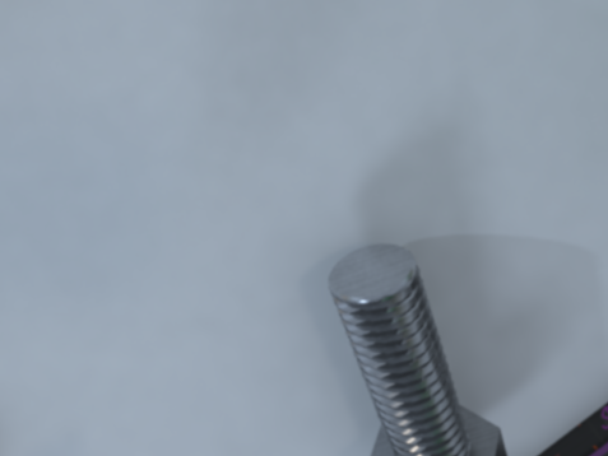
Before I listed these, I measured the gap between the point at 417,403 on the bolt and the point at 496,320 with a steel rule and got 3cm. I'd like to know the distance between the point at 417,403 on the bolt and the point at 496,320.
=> The stated value is 3cm.
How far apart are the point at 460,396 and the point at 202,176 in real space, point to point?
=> It comes to 8cm.
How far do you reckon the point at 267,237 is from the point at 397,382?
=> I get 4cm.
